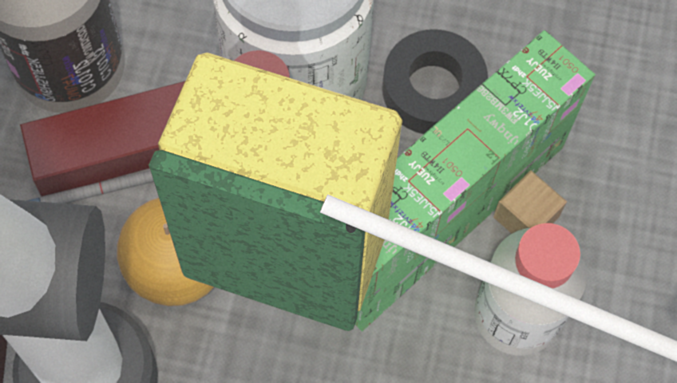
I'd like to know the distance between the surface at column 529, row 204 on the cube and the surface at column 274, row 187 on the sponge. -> It's about 0.384 metres.
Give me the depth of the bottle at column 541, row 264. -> The bottle at column 541, row 264 sits about 0.618 metres away.
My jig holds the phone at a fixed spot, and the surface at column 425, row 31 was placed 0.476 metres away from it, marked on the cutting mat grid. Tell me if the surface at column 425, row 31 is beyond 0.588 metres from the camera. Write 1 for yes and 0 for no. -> 0
